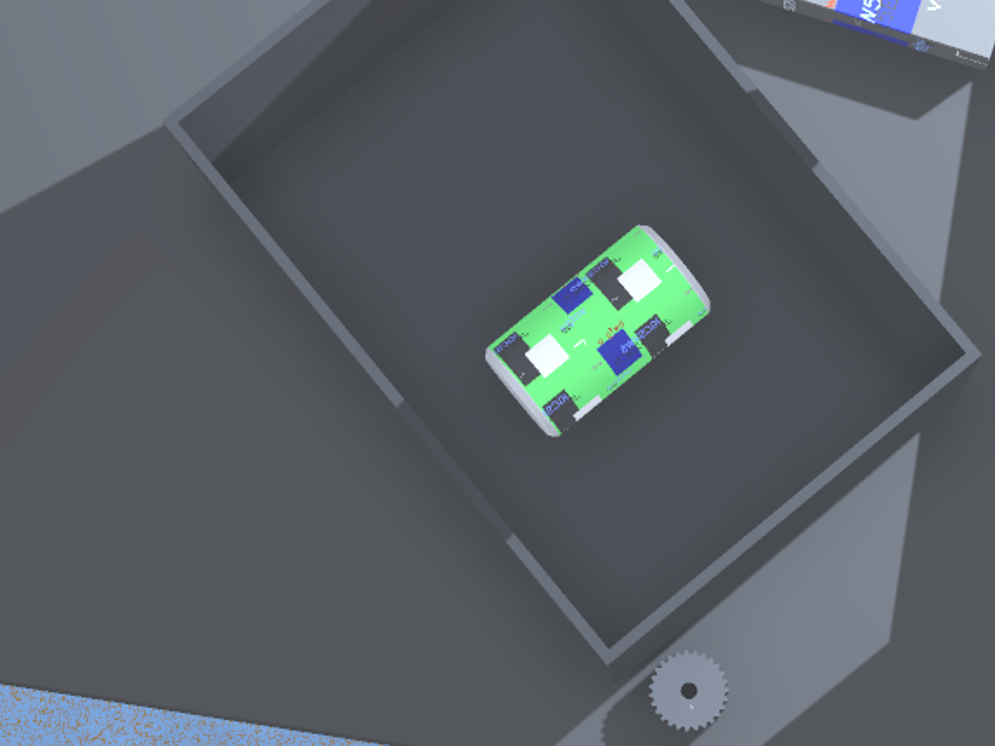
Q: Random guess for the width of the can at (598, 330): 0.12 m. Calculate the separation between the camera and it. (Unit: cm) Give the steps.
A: True size ~ 6.4 cm
Opposite edges: (563, 287), (634, 373)
Apparent size = sqrt((634 - 563)**2 + (373 - 287)**2) = 112 px
Focal length ~ 4010 px
Depth = focal length * true size / apparent size = 4010 * 6.4 / 112 = 229.1 cm
